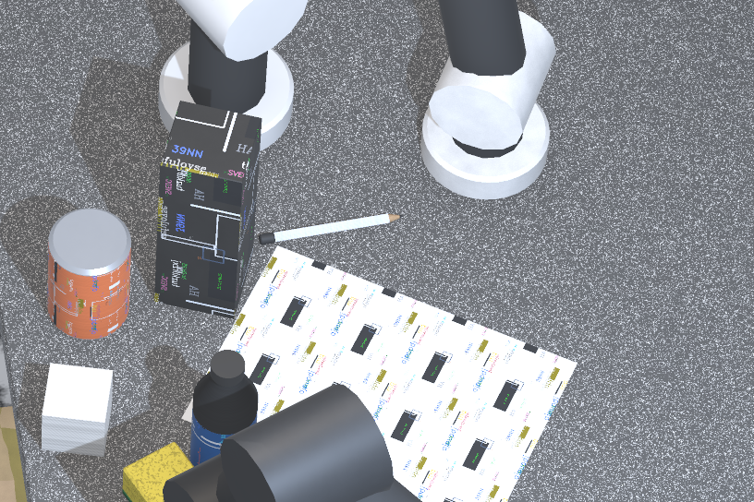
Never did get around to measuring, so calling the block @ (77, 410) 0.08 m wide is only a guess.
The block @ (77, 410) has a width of 0.06 m.
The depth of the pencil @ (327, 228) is 5.1 m.
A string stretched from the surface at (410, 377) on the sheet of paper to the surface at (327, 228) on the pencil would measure 0.17 m.
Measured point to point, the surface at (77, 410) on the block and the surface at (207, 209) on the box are 0.21 m apart.
